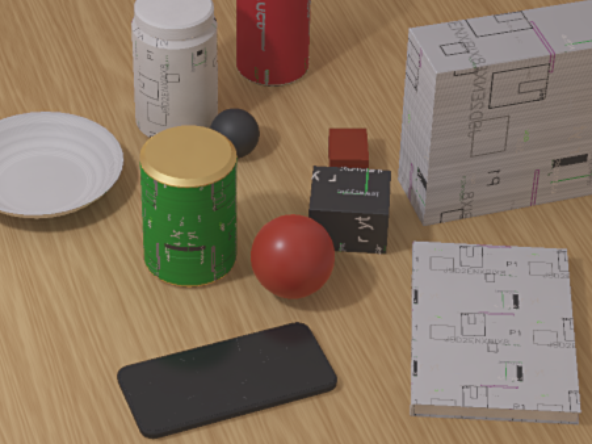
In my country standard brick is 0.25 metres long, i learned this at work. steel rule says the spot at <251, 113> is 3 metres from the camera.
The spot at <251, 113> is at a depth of 3 metres.
